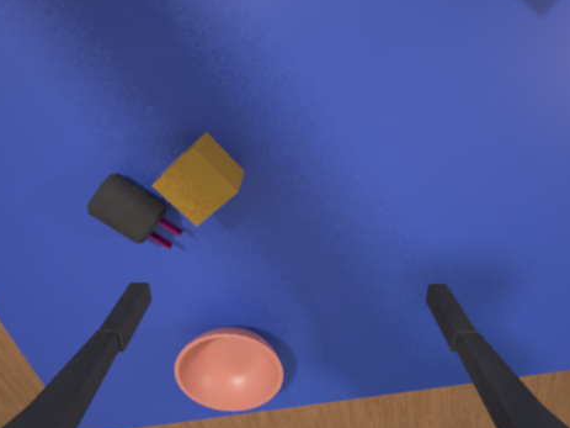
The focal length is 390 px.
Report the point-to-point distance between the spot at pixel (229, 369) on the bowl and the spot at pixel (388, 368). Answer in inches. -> Approx. 5.2 inches
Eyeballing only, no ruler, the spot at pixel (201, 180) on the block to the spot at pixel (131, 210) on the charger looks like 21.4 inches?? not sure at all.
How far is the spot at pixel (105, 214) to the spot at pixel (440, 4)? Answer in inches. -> Approx. 8.6 inches
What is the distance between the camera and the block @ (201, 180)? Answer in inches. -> Approx. 8.4 inches
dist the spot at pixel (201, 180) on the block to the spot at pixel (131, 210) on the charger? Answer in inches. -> Approx. 2 inches
